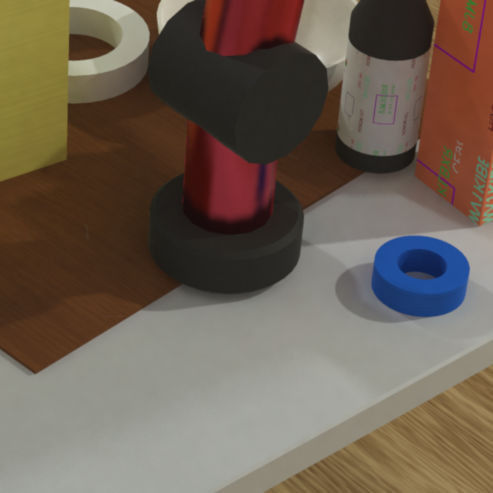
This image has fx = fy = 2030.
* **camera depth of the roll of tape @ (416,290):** 1.28 meters.
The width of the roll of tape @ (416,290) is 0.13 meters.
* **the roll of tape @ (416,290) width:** 0.13 meters.
